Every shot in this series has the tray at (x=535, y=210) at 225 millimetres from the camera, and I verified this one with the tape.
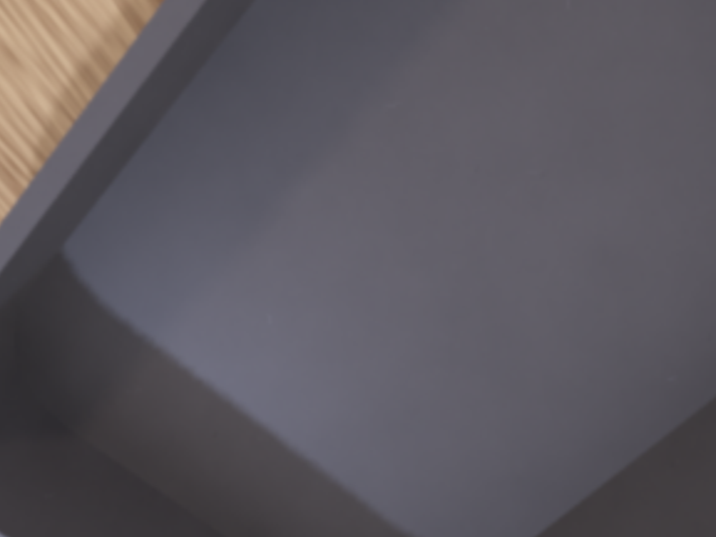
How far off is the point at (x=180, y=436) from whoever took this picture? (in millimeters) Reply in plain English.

The depth is 260 millimetres.

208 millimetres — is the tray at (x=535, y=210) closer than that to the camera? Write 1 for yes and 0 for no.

0

